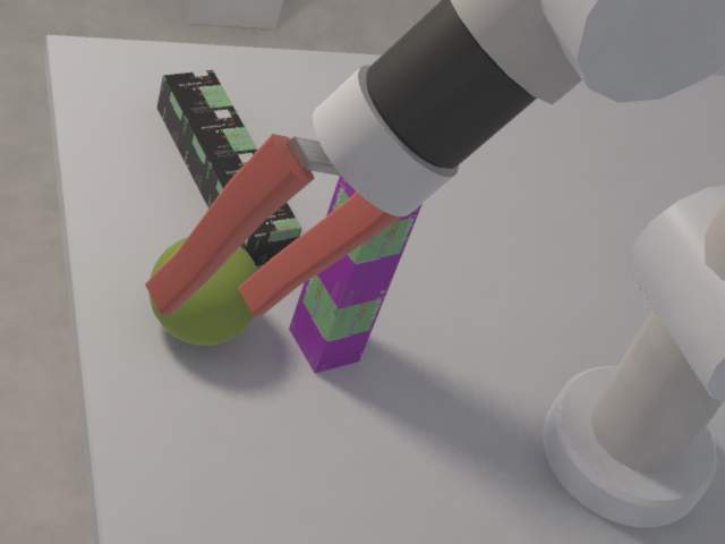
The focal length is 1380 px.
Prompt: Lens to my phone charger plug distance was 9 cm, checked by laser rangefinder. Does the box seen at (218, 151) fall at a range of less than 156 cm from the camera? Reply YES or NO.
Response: YES

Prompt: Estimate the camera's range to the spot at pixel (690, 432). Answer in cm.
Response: 99

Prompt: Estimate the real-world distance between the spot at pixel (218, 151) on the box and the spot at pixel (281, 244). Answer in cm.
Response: 10

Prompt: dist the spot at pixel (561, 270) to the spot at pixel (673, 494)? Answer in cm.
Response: 25

